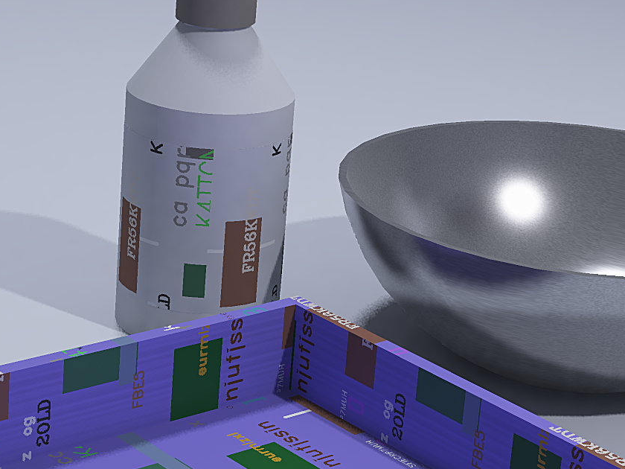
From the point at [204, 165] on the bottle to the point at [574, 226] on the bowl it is 19cm.
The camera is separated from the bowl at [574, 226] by 85cm.
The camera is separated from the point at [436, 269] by 71cm.
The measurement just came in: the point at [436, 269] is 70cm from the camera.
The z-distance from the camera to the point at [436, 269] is 70cm.
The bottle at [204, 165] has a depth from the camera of 73cm.
